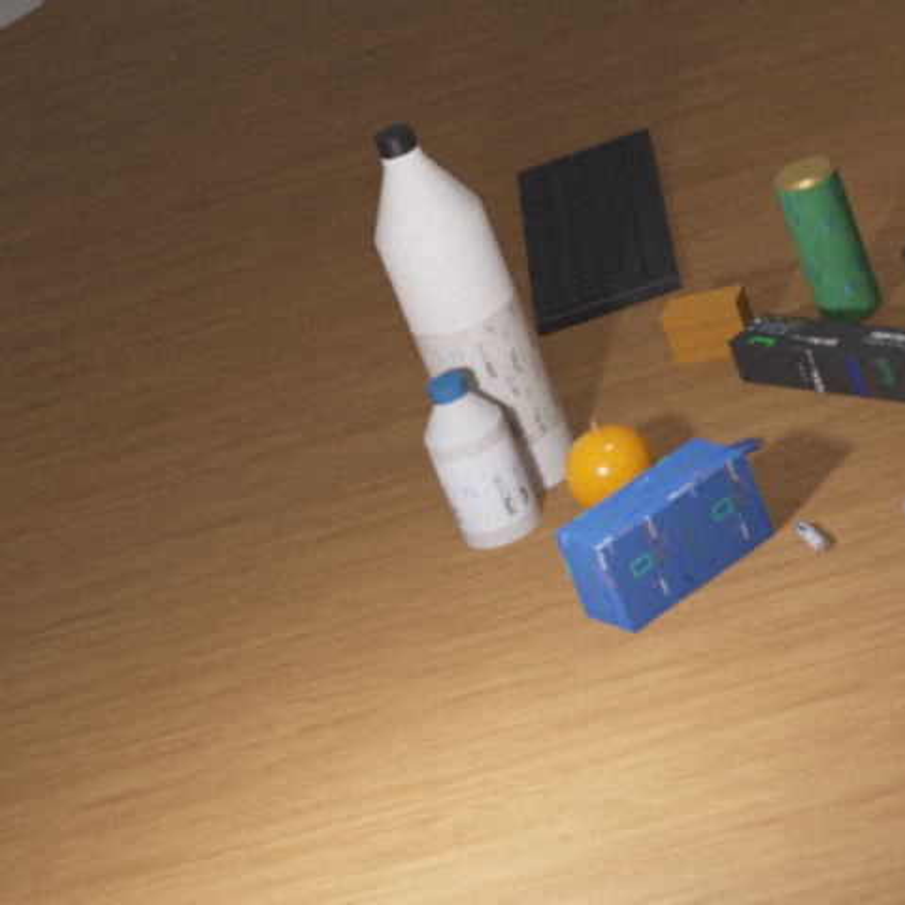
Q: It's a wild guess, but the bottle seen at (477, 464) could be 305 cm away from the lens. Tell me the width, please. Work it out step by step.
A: Depth ≈ 318.2 cm
Opposite edges: (437, 473), (514, 442)
Size in the image = √((514 − 437)² + (473 − 442)²) = 83 px
Focal length ≈ 4100 px
Physical size = depth × size in the image ÷ focal length = 318.2 × 83 ÷ 4100 = 6.4 cm
